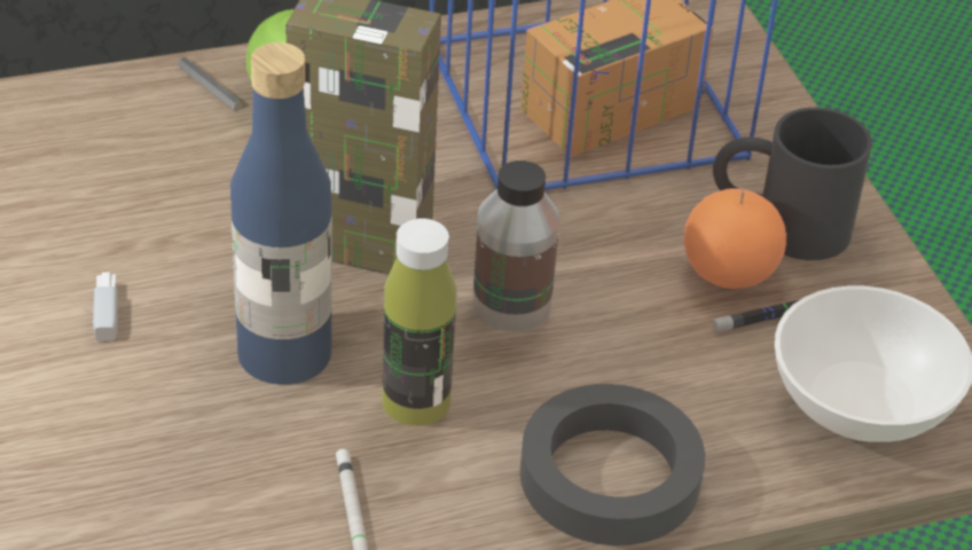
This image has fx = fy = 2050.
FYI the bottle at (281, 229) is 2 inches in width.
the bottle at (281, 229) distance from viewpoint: 41 inches.
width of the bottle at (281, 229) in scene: 2 inches.
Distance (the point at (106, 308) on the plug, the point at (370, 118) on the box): 7 inches.
